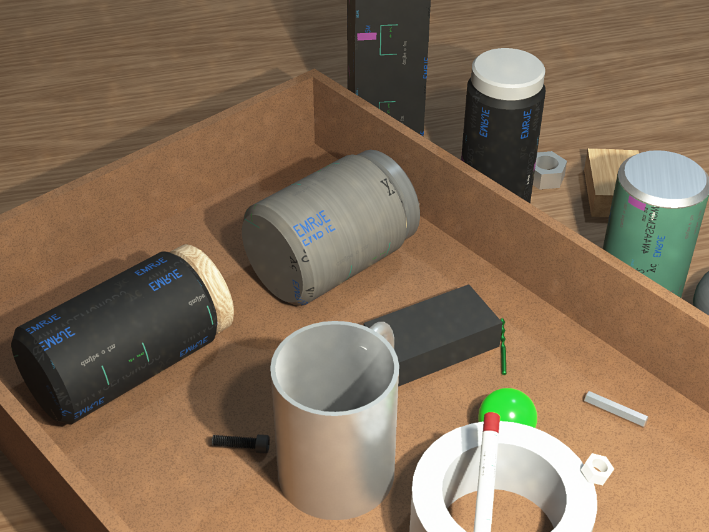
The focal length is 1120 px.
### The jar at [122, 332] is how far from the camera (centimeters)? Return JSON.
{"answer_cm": 75.8}

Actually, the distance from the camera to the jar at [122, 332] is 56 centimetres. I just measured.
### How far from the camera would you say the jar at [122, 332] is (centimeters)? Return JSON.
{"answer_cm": 56}

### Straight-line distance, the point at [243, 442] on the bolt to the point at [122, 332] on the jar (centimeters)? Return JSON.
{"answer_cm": 8.2}

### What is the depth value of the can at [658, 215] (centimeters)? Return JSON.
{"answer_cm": 58.2}

